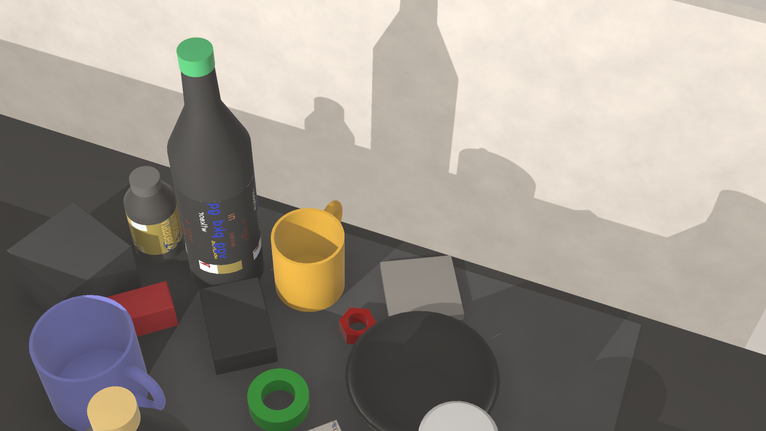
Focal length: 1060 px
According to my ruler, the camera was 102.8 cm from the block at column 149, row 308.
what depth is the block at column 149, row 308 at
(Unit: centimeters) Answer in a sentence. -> The depth of the block at column 149, row 308 is 102.8 centimetres.
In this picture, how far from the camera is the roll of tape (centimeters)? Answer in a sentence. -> The distance between the lens and the roll of tape is 100.3 centimetres.
